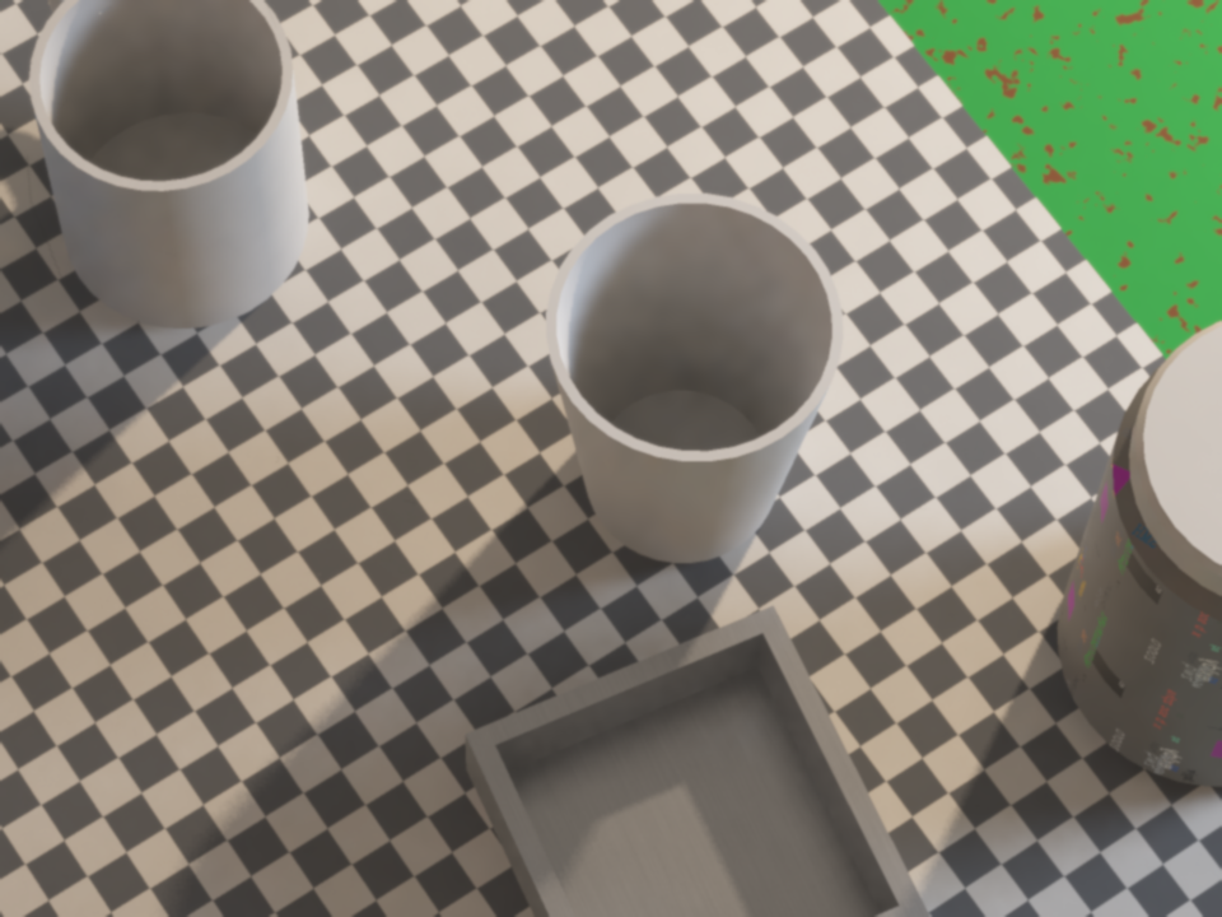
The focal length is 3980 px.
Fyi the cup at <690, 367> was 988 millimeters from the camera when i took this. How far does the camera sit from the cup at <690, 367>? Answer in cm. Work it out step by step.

Depth = 98.8 cm (from the question)
There's nothing to calculate: the depth is 98.8 cm.
